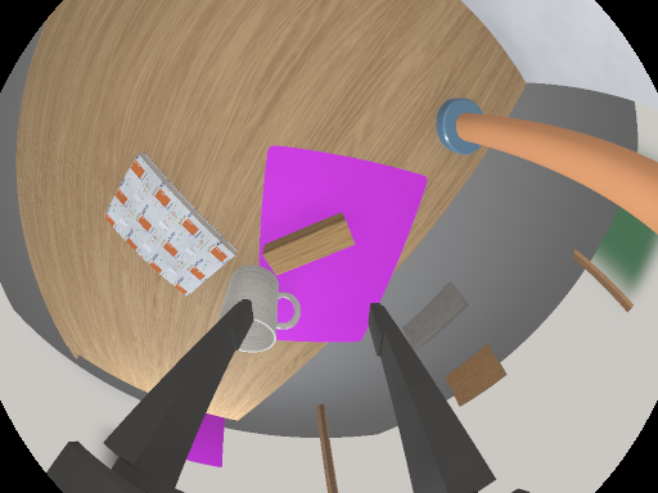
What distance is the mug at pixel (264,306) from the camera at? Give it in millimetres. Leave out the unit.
299
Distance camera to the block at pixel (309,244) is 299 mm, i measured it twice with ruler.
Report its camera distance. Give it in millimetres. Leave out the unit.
299
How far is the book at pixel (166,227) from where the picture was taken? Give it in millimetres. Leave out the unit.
266
